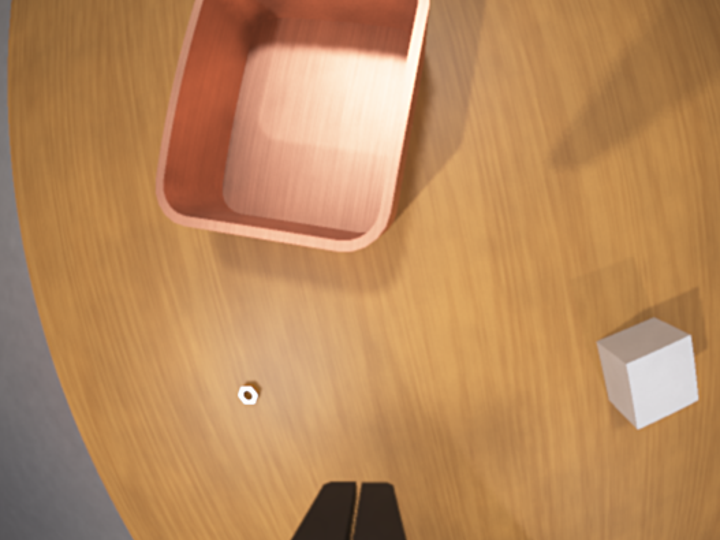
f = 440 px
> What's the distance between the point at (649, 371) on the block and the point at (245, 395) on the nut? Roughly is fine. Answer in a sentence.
A string stretched from the point at (649, 371) on the block to the point at (245, 395) on the nut would measure 8 inches.
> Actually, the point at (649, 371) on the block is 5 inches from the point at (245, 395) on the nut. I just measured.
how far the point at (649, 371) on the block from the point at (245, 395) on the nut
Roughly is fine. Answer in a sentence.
The point at (649, 371) on the block and the point at (245, 395) on the nut are 5 inches apart.
